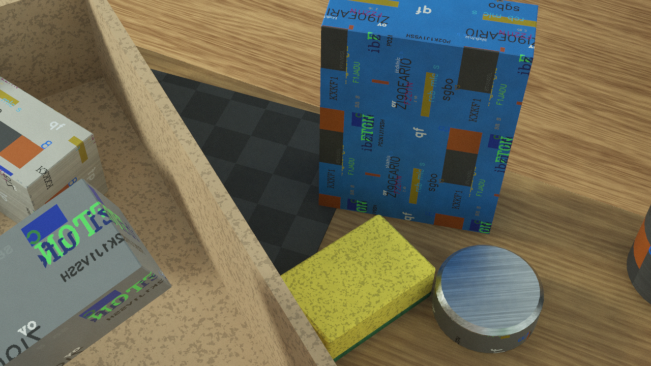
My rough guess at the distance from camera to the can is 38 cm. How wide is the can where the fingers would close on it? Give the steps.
Depth: about 72.9 cm
Edge pixels: (434, 283), (539, 314)
Apparent size = sqrt((539 - 434)^2 + (314 - 283)^2) = 109 px
Focal length: about 940 px
Real size = depth * apparent size / focal length = 72.9 * 109 / 940 = 8.5 cm
